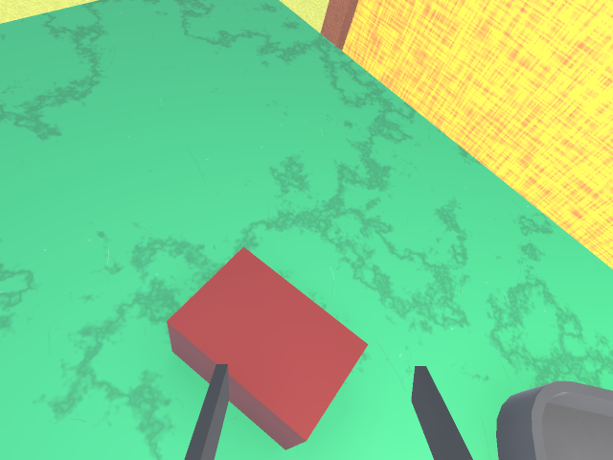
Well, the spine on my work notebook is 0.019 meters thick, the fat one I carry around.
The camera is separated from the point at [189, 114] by 0.296 meters.
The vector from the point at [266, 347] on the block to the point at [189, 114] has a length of 0.193 meters.
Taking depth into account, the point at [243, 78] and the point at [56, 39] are 0.14 meters apart.
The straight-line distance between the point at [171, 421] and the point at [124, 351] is 0.042 meters.
